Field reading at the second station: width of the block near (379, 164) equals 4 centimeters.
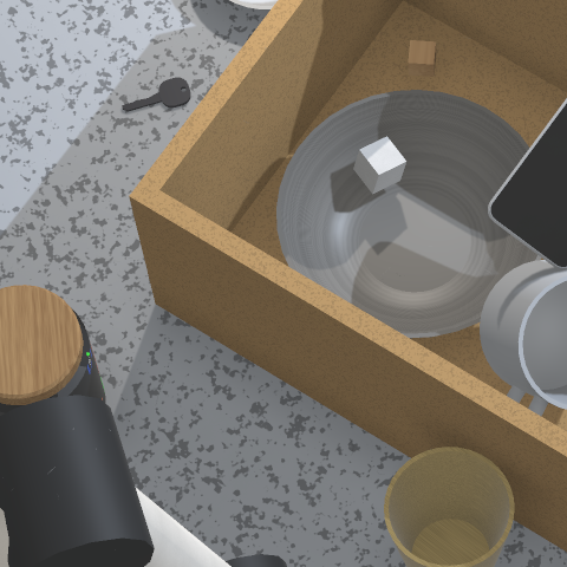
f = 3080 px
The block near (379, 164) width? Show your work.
True size ≈ 4.0 cm (given)
Answer: 4.0 cm
